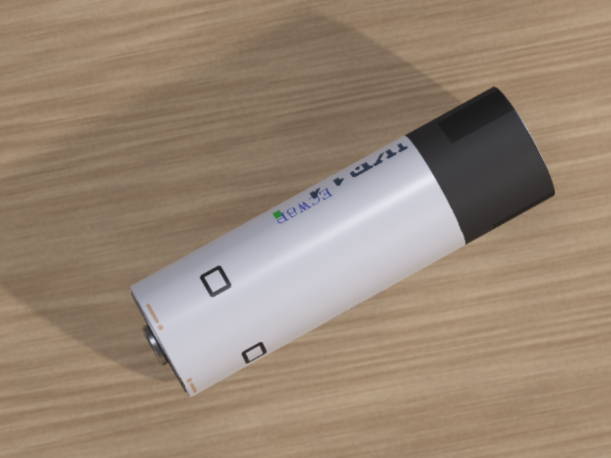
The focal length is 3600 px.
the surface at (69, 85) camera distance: 63 centimeters
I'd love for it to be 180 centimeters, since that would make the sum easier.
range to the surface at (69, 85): 63 centimeters
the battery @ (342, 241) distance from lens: 59 centimeters
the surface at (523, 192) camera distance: 59 centimeters
